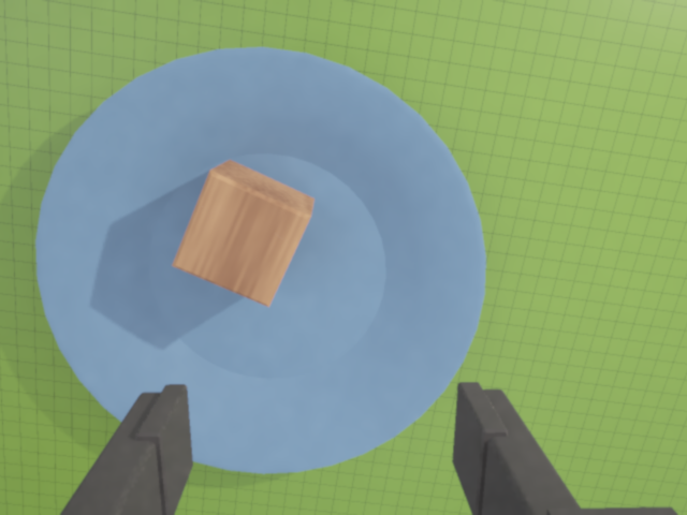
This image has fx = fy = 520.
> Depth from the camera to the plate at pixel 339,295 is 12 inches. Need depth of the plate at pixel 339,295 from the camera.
12 inches from the camera.
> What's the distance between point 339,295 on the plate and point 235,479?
It comes to 5.9 inches.
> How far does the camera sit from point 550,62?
The depth is 10.8 inches.
